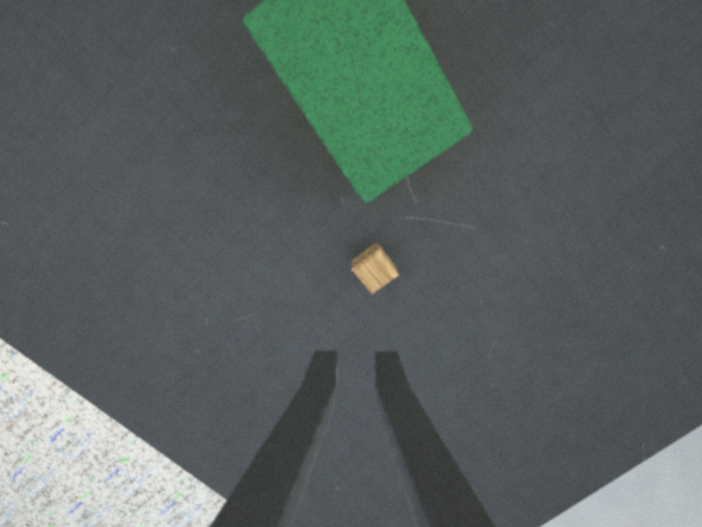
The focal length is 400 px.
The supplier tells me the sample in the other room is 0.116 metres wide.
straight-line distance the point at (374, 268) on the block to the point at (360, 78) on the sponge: 0.091 metres.
